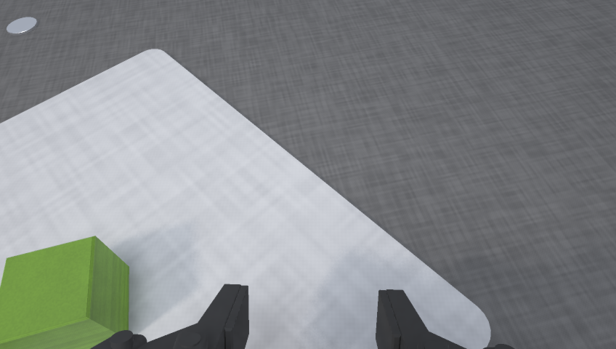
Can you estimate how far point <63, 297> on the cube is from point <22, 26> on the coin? about 9.9 inches
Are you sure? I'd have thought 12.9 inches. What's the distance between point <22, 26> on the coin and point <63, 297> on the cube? about 9.9 inches
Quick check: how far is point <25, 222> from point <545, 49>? about 12.2 inches
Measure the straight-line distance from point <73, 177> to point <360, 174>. about 5.7 inches
